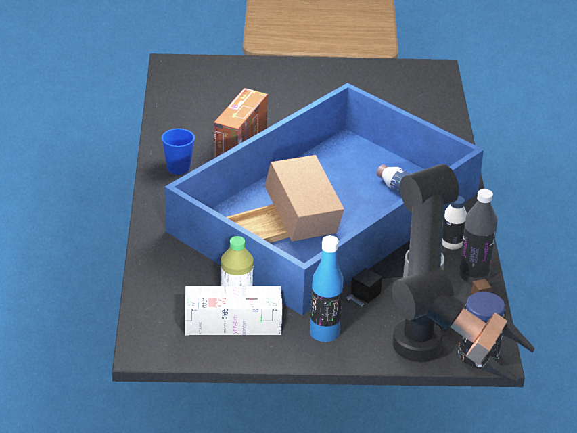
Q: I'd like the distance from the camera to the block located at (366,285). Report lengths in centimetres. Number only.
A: 297
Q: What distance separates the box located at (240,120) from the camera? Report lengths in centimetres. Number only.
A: 334
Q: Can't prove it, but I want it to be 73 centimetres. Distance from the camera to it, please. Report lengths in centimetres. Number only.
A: 334
